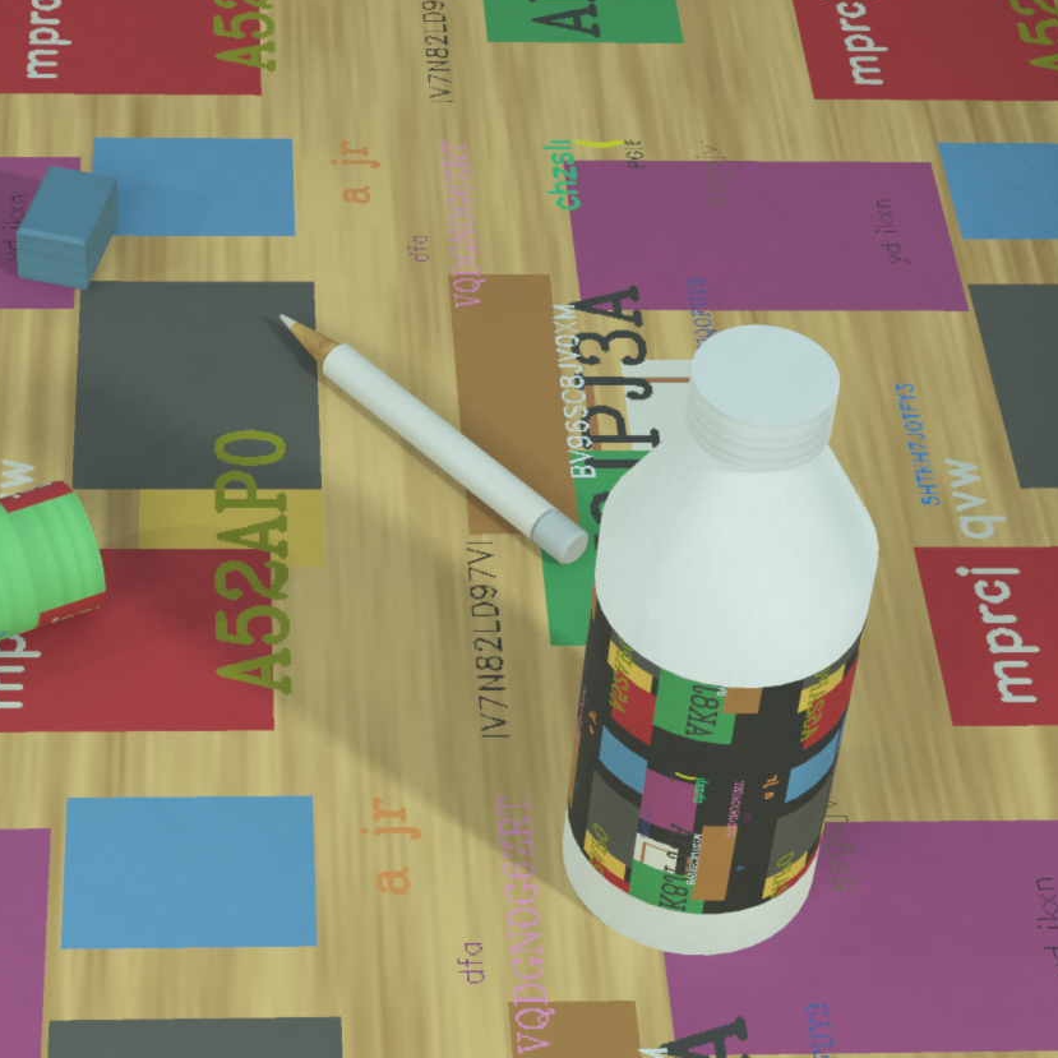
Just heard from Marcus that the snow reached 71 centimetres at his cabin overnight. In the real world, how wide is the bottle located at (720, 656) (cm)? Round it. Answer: 6 centimetres.
